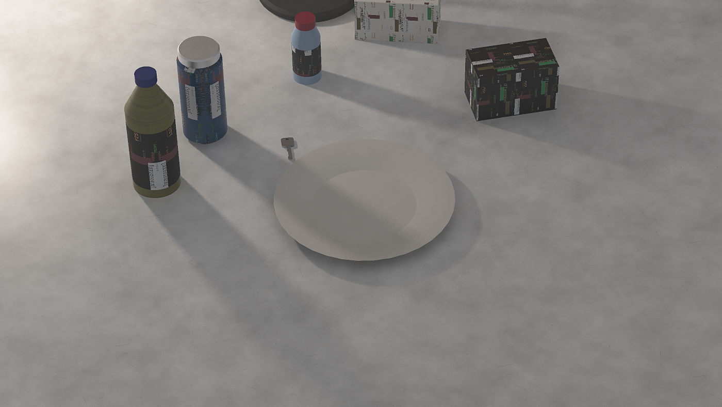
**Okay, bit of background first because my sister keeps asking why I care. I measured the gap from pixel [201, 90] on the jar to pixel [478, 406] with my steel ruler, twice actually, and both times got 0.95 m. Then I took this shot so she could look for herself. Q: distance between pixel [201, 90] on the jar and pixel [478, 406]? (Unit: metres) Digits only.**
0.95

